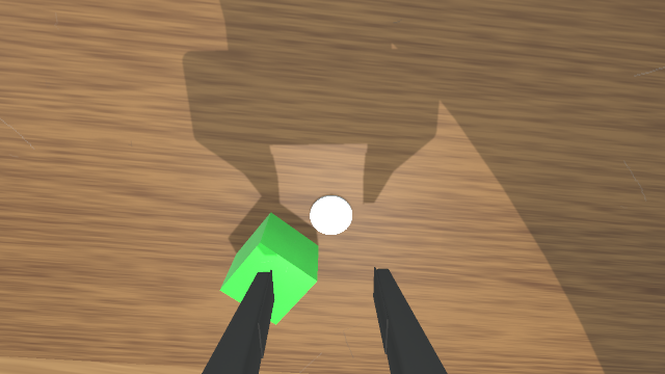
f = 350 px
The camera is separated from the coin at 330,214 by 8.2 inches.
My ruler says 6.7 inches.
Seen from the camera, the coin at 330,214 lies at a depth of 6.7 inches.
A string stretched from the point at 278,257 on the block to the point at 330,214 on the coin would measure 1.4 inches.
